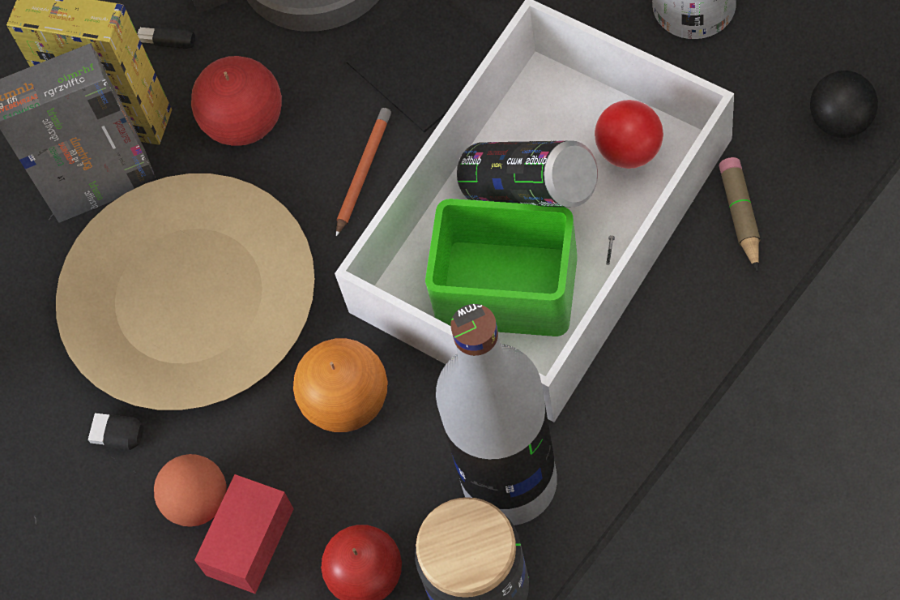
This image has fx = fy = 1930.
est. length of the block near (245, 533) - 0.08 m
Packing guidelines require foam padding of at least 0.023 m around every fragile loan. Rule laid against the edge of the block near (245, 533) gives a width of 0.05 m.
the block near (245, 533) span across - 0.05 m
